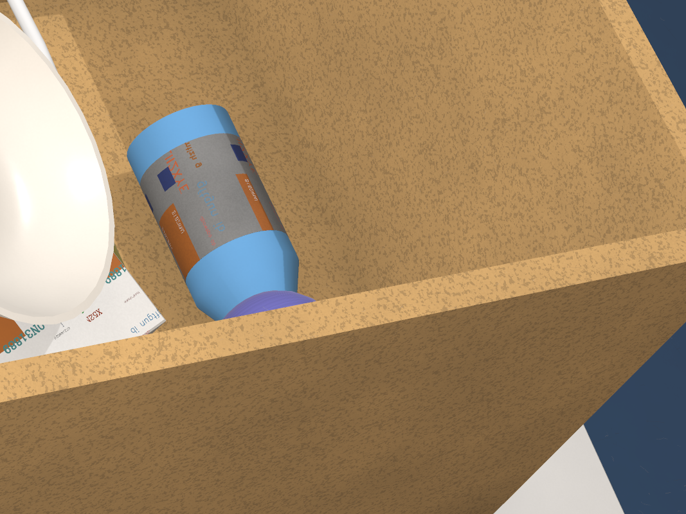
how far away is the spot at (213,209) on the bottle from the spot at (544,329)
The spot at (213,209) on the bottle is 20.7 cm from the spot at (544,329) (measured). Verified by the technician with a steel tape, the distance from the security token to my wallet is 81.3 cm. Straight-line distance, the spot at (213,209) on the bottle to the spot at (544,329): 20.7 cm.
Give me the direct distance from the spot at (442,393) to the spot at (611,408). The distance from the spot at (442,393) to the spot at (611,408) is 150.5 cm.
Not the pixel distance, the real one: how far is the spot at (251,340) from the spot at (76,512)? As the crow flies, the spot at (251,340) to the spot at (76,512) is 11.4 cm.
